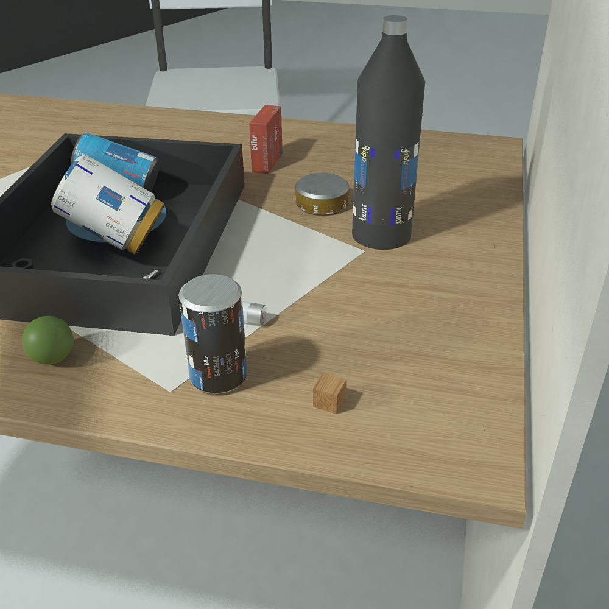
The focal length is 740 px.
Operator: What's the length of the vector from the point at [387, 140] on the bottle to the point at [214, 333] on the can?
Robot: approximately 0.374 meters
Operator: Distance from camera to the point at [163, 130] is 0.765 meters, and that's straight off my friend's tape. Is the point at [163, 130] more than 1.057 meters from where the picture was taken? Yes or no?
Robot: no
